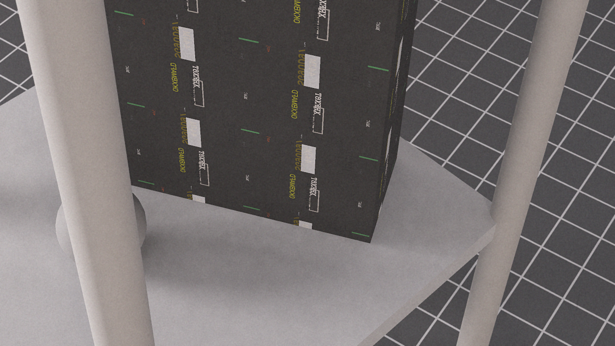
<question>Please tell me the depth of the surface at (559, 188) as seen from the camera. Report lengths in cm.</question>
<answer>About 100.6 centimeters</answer>
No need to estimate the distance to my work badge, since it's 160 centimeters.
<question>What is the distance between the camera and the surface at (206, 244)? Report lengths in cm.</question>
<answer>About 53.7 centimeters</answer>
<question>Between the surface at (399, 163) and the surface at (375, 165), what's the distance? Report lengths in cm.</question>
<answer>About 8.3 centimeters</answer>
